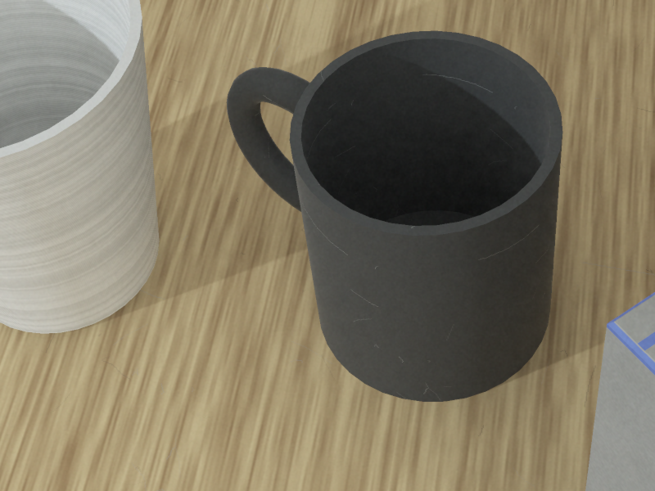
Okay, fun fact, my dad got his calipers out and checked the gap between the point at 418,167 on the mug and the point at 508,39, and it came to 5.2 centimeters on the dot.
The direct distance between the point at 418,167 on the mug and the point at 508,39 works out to 5.2 centimeters.
